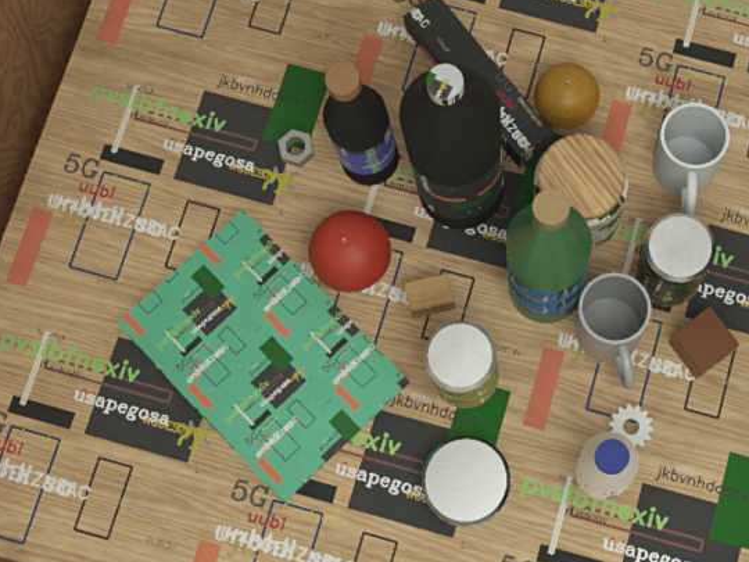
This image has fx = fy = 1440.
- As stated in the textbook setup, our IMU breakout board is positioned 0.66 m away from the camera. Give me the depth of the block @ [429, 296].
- roughly 1.41 m
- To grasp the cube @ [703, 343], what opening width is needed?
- roughly 0.05 m
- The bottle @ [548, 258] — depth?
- roughly 1.23 m
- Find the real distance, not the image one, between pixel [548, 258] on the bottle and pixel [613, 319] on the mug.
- roughly 0.23 m
